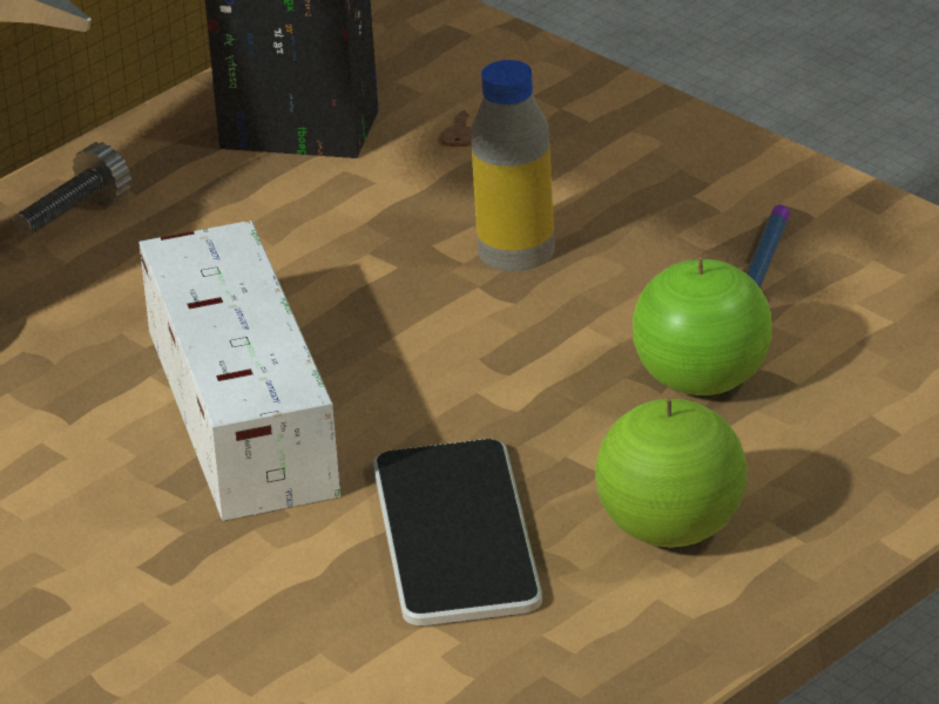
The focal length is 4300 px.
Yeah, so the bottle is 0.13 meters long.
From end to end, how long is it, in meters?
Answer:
0.13 meters
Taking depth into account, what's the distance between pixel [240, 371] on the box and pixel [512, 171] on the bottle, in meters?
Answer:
0.24 meters
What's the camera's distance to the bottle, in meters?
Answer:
2.54 meters
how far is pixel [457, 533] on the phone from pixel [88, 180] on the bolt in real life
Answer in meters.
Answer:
0.42 meters
